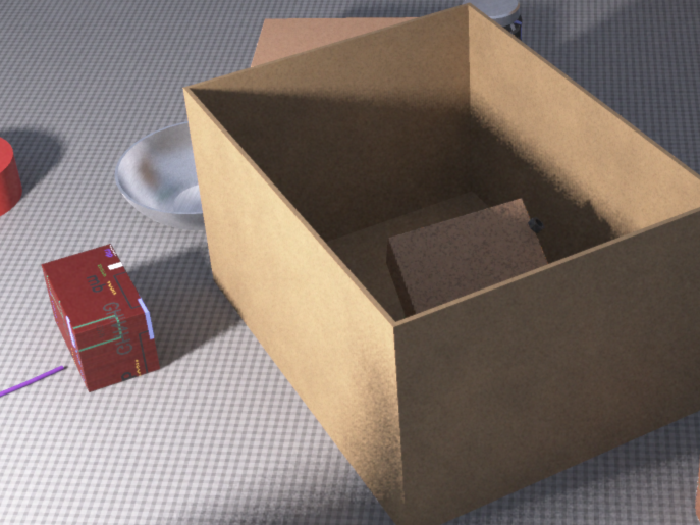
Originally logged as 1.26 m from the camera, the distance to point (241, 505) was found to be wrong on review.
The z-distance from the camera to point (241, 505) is 1.21 m.
